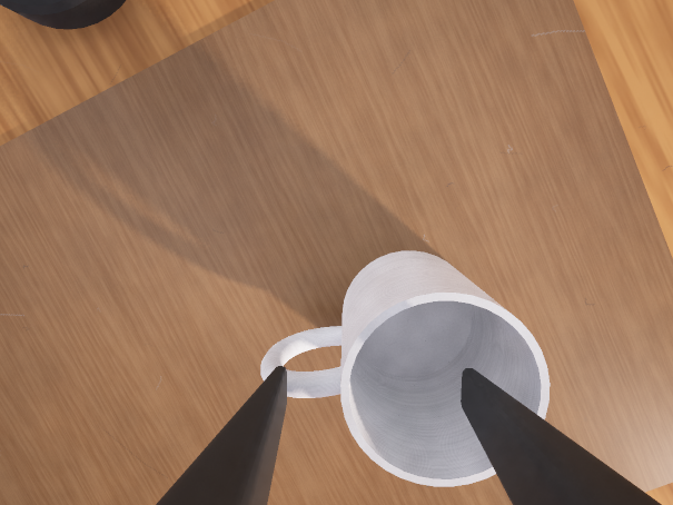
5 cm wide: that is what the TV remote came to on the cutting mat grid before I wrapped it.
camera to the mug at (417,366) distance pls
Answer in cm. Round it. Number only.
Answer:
23
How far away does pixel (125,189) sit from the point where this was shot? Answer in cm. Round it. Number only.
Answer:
22
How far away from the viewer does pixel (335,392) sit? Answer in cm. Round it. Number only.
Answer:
16
